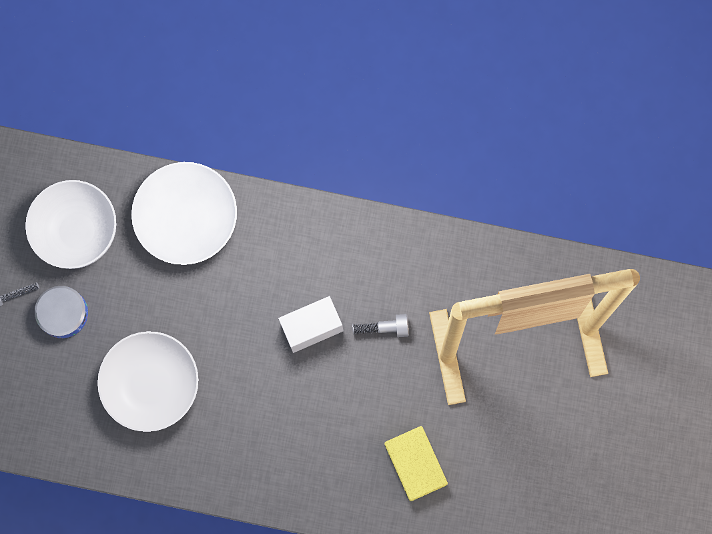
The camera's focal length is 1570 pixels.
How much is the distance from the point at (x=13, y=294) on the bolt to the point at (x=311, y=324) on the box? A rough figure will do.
Approx. 51 cm.

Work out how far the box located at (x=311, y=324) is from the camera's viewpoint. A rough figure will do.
Approx. 260 cm.

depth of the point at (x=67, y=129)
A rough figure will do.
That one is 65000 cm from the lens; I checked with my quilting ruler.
Roughly 347 cm. The 65000 cm figure must have the wrong number or unit.

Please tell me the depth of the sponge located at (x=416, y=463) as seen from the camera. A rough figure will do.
Approx. 259 cm.

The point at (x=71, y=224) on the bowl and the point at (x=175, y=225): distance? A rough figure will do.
Approx. 18 cm.

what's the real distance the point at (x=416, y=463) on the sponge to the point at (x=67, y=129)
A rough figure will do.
Approx. 130 cm.

